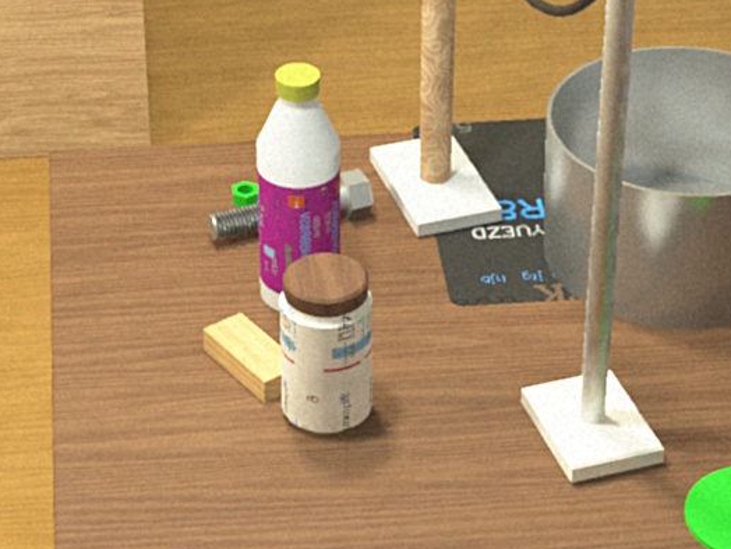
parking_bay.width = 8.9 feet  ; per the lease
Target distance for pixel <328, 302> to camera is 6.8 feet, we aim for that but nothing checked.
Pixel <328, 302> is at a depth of 5.6 feet.
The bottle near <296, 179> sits 6 feet from the camera.
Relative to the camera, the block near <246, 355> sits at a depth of 6 feet.
